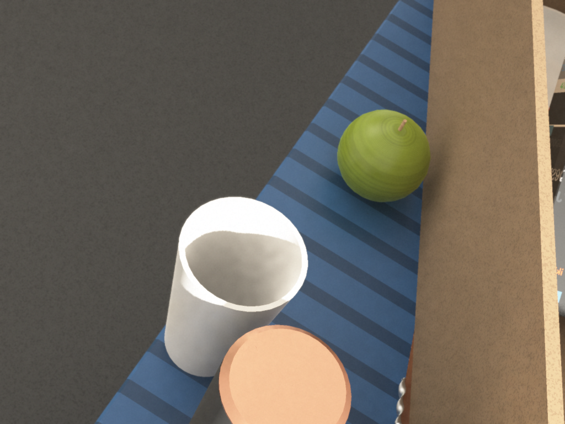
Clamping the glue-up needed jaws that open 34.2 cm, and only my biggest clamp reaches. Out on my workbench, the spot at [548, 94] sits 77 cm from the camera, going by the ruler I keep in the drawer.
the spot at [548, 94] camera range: 77 cm
